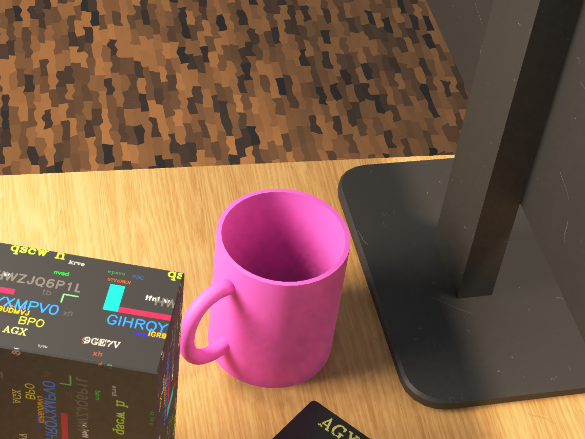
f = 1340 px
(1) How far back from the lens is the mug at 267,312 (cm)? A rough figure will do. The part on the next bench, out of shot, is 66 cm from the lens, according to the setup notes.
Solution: around 80 cm
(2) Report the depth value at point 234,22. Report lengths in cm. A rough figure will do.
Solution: around 259 cm
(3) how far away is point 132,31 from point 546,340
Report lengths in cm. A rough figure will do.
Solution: around 178 cm
